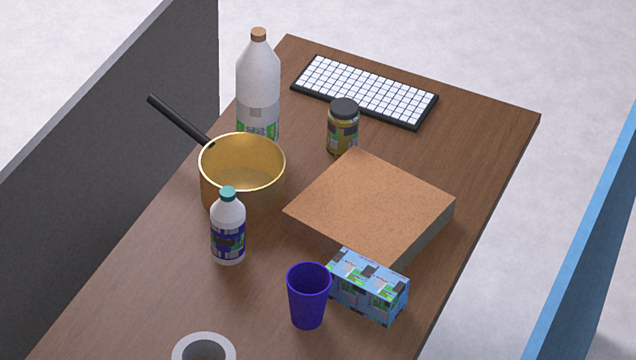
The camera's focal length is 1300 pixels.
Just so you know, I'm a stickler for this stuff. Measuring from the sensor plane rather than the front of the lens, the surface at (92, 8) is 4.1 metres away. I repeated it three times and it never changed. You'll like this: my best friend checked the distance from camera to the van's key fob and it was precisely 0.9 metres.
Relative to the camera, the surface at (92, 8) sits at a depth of 4.1 metres.
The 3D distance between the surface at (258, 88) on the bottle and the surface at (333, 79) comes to 0.4 metres.
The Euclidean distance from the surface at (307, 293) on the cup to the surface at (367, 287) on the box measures 0.1 metres.
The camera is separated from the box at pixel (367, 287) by 2.4 metres.
